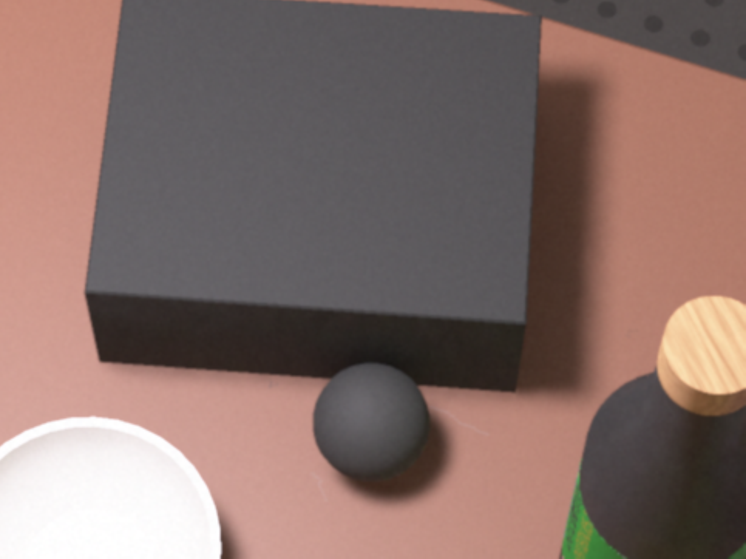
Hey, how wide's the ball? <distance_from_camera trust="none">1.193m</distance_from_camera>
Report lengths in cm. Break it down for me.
Depth ≈ 97.8 cm
Opposite edges: (312, 423), (428, 423)
Apparent size = 428 - 312 = 116 px
Focal length ≈ 2730 px
True size = depth · apparent size / focal length = 97.8 · 116 / 2730 = 4.2 cm
